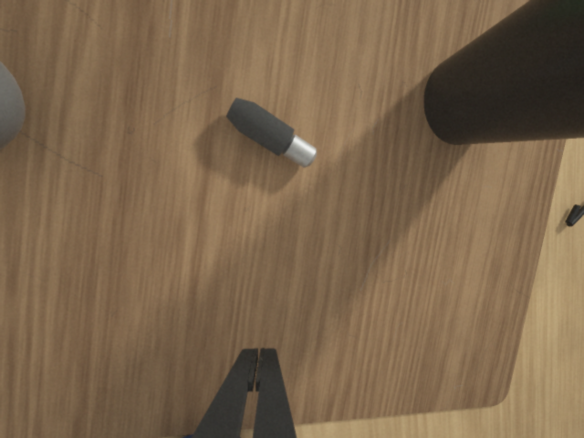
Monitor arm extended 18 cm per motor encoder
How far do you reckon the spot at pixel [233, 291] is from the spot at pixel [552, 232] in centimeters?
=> That's roughly 21 cm.
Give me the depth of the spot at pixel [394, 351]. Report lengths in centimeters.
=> Its depth is about 15 cm.
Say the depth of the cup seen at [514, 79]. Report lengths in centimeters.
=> Somewhere near 9 cm.
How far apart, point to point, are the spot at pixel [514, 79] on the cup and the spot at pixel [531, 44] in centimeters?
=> approx 1 cm
